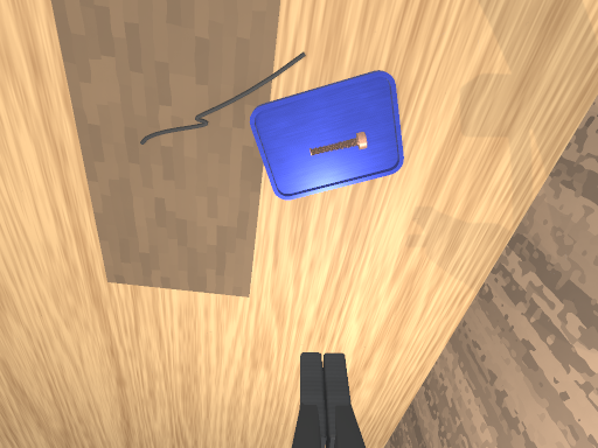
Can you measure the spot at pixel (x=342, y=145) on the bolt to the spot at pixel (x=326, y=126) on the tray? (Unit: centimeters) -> 2.9 centimeters
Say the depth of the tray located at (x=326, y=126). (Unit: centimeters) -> 37.3 centimeters
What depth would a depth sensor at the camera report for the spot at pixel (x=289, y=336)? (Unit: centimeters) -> 56.9 centimeters
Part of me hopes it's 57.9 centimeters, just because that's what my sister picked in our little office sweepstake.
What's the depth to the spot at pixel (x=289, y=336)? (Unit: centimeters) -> 56.9 centimeters
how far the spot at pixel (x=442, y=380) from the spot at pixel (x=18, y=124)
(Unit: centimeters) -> 89 centimeters
